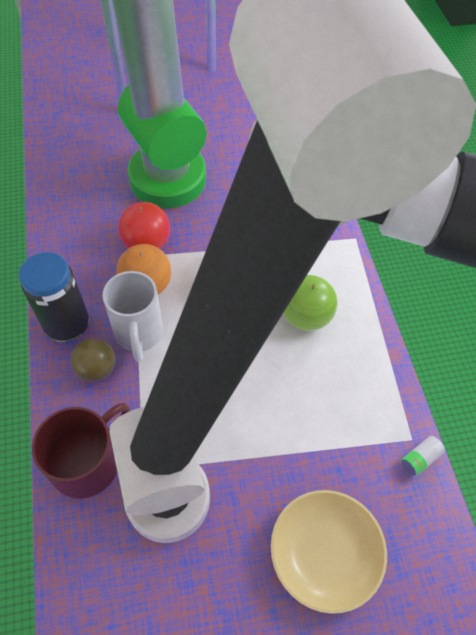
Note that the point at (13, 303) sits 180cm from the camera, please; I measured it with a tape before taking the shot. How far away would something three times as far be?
It works out to 540cm.
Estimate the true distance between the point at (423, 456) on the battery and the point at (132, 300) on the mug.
I get 39.6cm.
